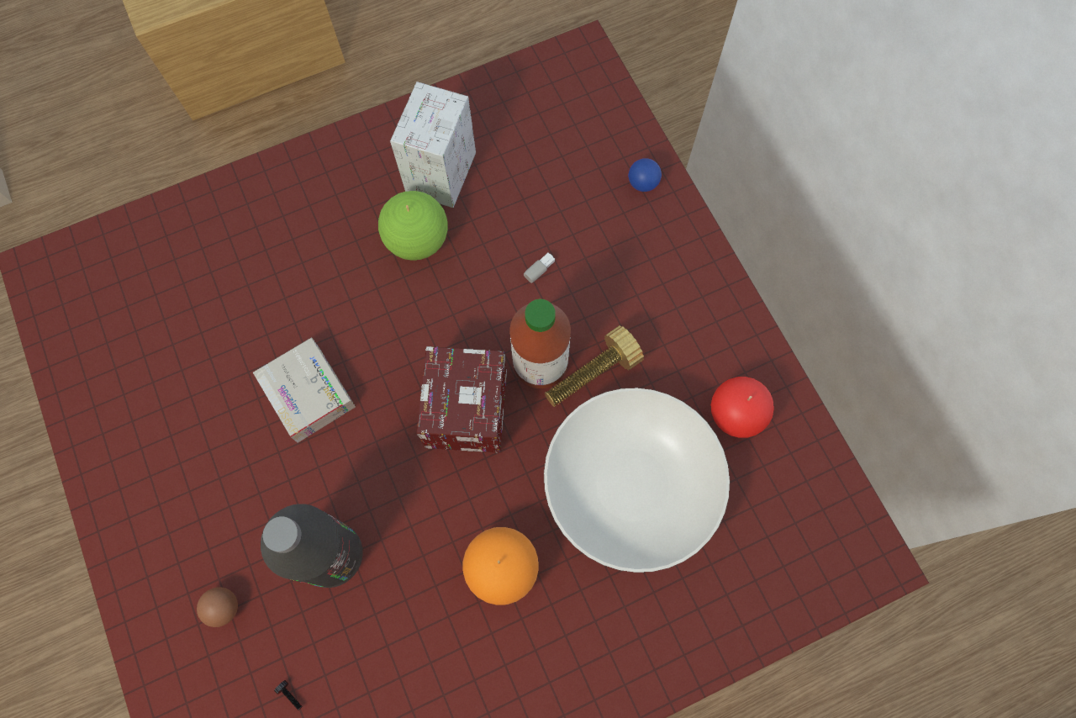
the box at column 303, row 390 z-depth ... 94.9 cm.
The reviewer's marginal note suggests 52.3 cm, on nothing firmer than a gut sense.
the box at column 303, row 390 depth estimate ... 94.9 cm.
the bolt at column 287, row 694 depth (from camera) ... 87 cm.
